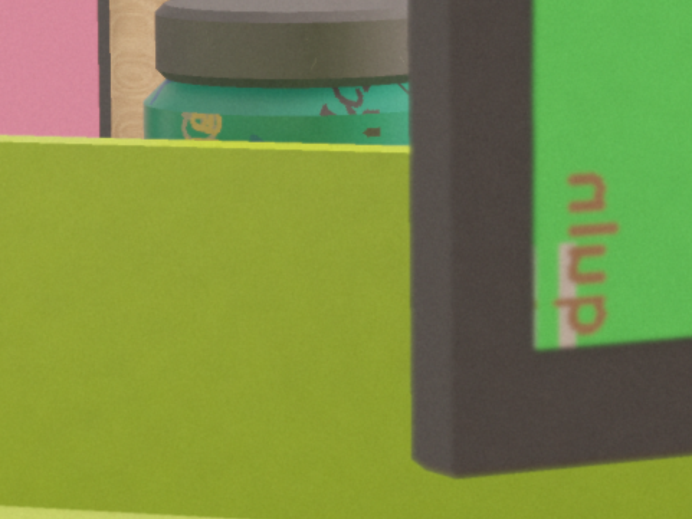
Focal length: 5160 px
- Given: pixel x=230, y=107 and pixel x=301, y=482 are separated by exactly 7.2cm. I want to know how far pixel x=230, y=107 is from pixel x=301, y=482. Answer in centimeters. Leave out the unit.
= 7.2
